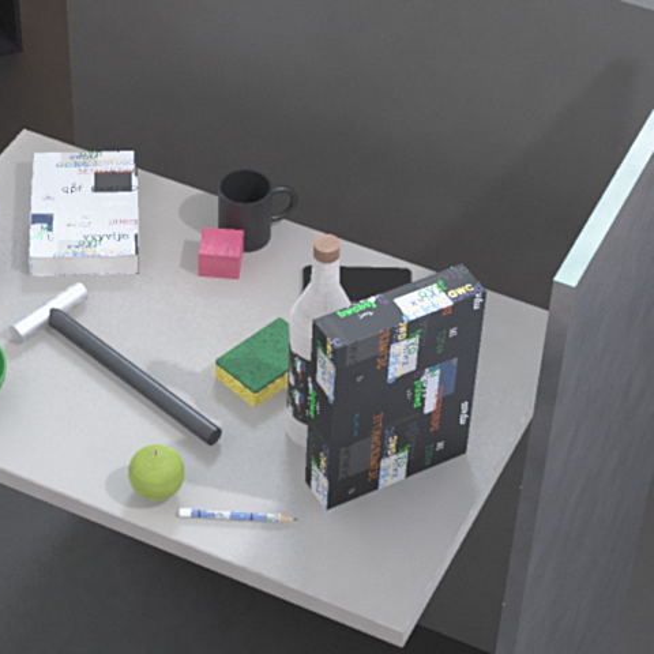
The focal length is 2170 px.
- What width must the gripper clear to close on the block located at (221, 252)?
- roughly 0.05 m
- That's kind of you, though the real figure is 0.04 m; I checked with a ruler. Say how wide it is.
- 0.04 m
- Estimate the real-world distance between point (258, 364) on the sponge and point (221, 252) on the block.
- roughly 0.14 m
